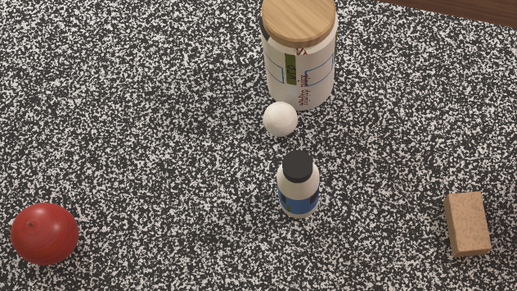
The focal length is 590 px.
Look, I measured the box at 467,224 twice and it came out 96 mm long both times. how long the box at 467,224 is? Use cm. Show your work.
Real span = 9.6 cm (your figure)
There's nothing to calculate: the length is 9.6 cm.
